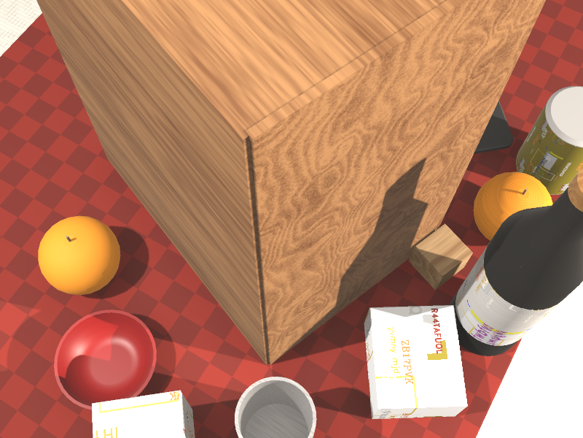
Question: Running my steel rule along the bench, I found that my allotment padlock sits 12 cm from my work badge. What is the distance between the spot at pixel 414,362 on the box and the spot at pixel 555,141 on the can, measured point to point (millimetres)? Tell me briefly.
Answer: roughly 266 mm

